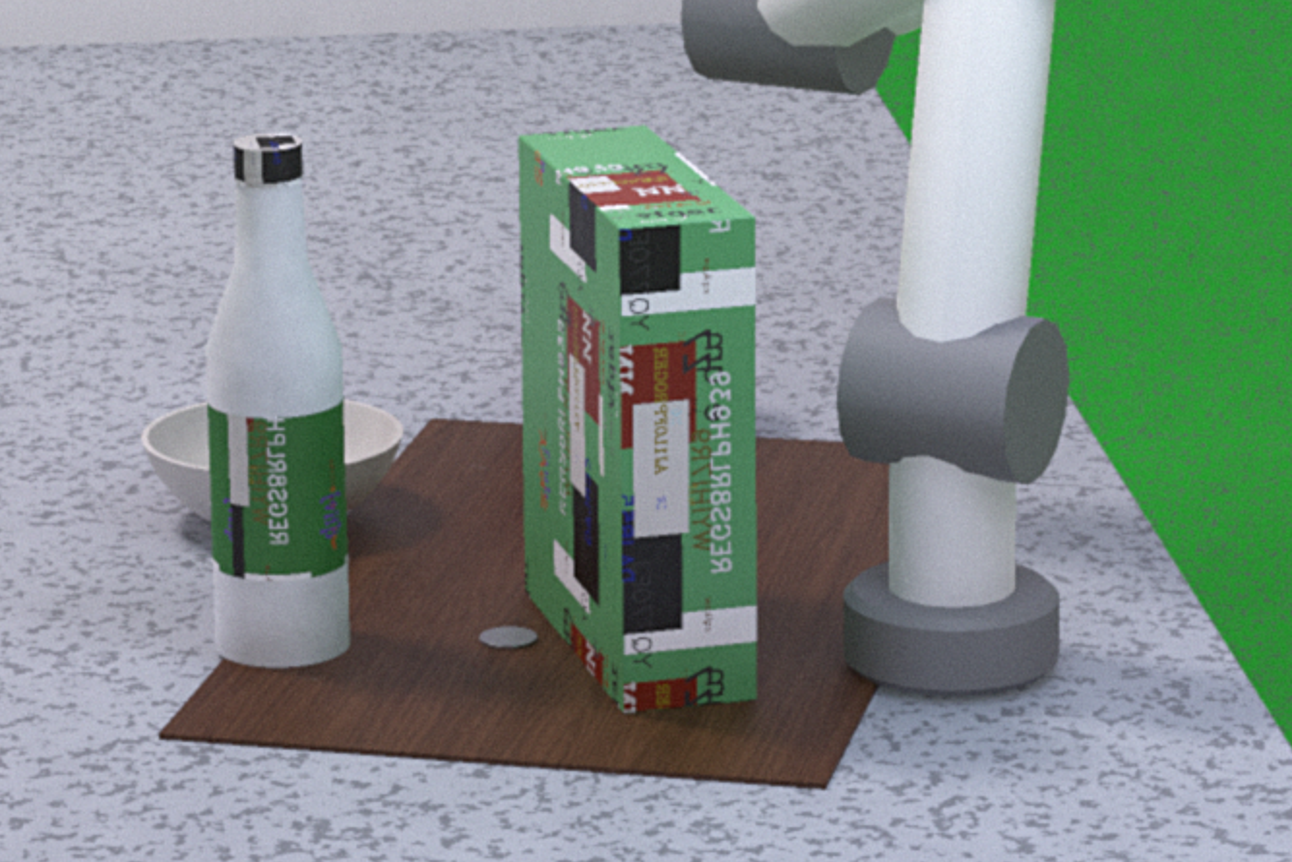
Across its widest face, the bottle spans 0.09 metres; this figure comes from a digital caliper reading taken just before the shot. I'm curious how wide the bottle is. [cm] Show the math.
Physical size = 9.0 cm (as stated)
No estimate is needed, so the answer is 9.0 cm.
